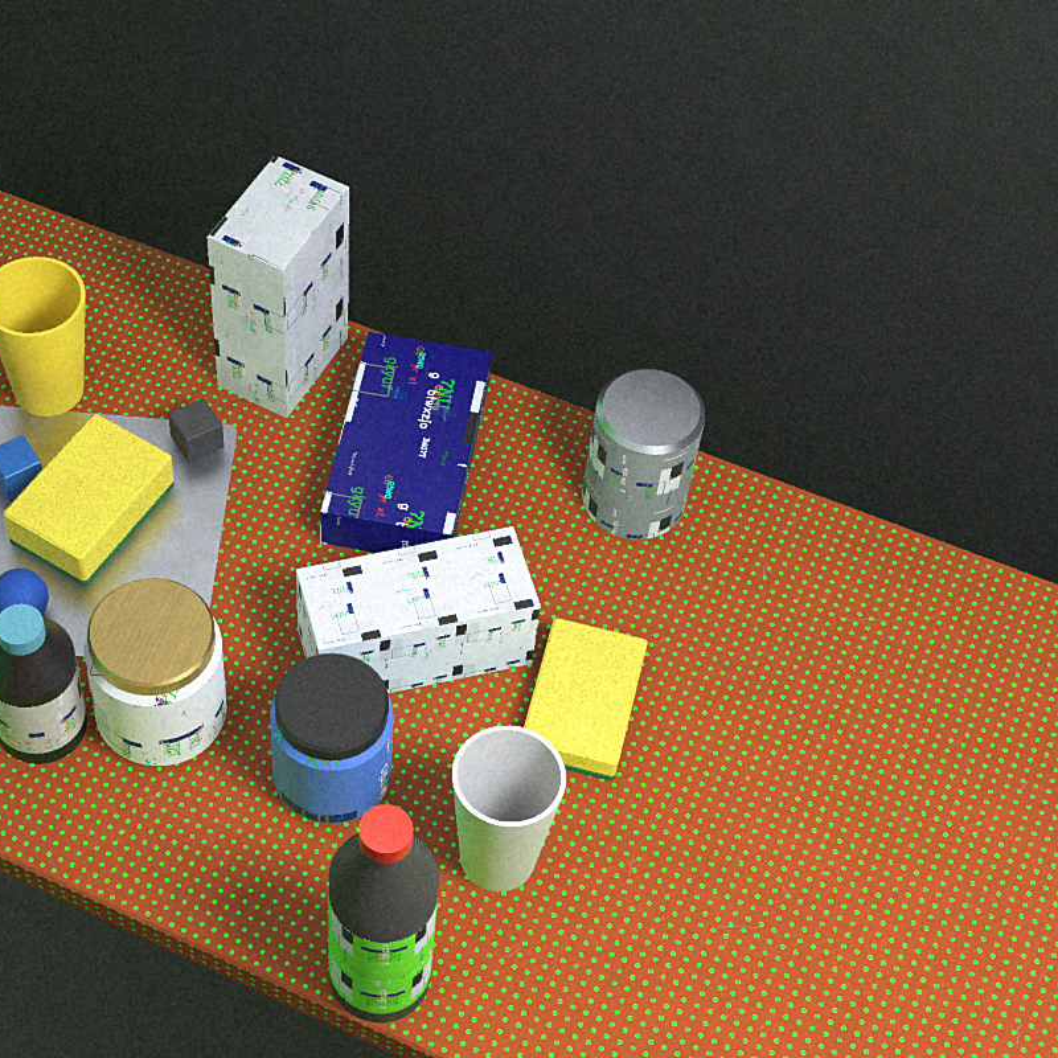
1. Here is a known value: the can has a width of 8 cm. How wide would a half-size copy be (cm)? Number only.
4
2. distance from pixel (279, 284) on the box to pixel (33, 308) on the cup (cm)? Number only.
24
